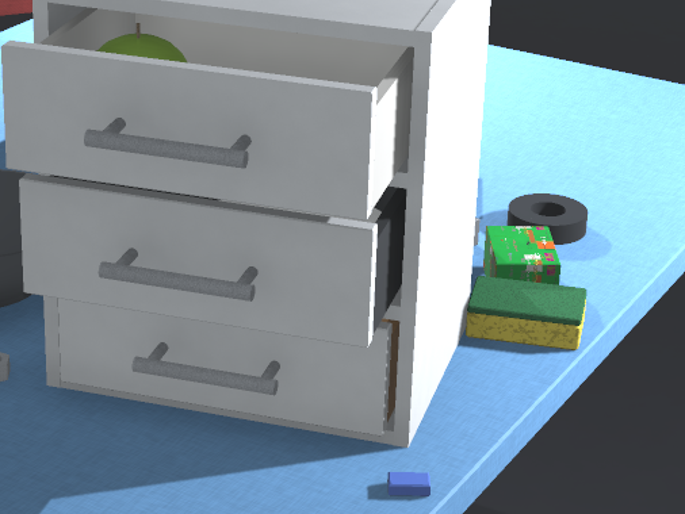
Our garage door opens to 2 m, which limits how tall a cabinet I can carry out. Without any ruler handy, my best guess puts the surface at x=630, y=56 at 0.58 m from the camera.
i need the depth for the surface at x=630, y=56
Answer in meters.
4.59 m or so.
